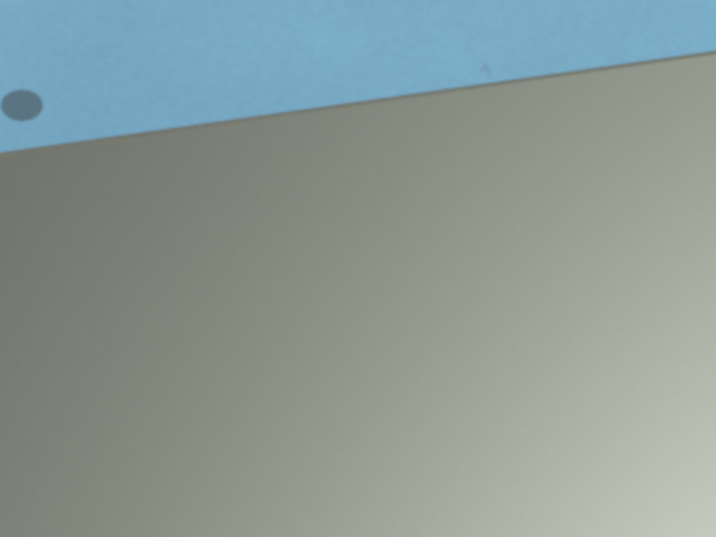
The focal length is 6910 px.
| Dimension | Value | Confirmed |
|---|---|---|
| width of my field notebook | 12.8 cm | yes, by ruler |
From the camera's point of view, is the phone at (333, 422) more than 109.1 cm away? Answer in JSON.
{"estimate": false}
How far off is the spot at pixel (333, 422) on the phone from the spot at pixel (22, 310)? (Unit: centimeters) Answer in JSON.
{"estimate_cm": 3.5}
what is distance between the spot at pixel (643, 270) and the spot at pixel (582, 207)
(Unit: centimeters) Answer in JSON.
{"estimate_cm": 1}
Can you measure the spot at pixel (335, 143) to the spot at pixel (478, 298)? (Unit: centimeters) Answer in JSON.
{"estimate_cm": 2.6}
